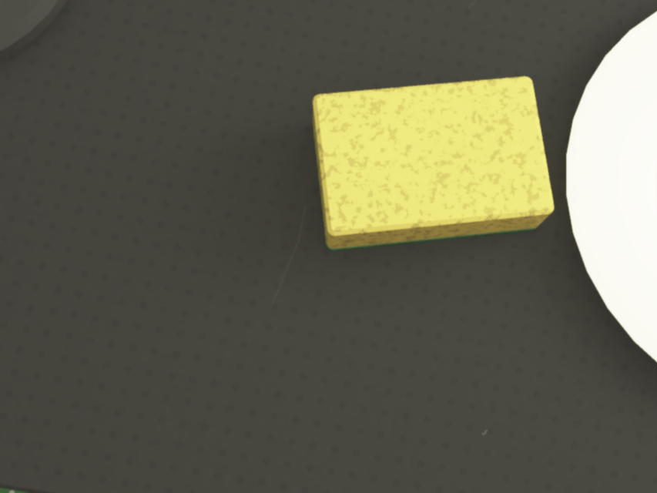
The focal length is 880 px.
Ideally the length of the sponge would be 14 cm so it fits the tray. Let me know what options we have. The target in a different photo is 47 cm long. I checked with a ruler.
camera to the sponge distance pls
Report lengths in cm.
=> Seen from the camera, the sponge lies at a depth of 42.7 cm.
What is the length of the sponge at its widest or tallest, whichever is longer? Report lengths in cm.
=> The longest visible dimension of the sponge is 11.1 cm.
